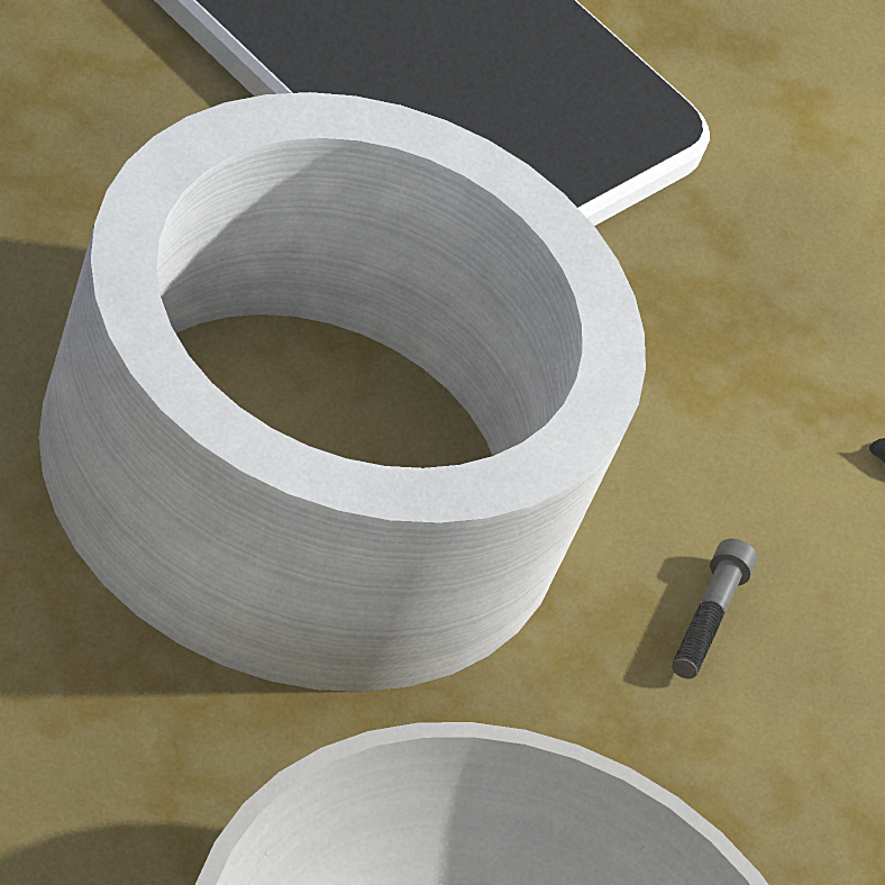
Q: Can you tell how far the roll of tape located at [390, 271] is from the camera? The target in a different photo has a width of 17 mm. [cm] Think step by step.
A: Real size: about 9.6 cm
Edge pixels: (81, 269), (584, 513)
Size in the image = sqrt((584 - 81)^2 + (513 - 269)^2) = 559 px
Focal length: about 3420 px
Depth = focal length * real size / size in the image = 3420 * 9.6 / 559 = 58.7 cm
